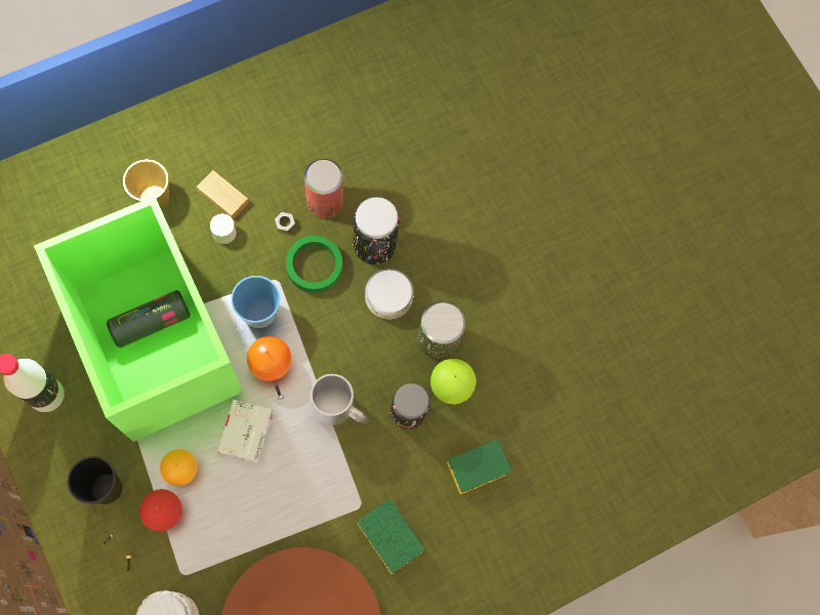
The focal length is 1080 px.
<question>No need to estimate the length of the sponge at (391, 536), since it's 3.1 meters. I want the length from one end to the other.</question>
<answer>Roughly 0.1 meters. The 3.1 meters figure must have the wrong number or unit.</answer>
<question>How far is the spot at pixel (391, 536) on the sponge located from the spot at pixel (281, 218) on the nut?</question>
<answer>Roughly 0.6 meters.</answer>
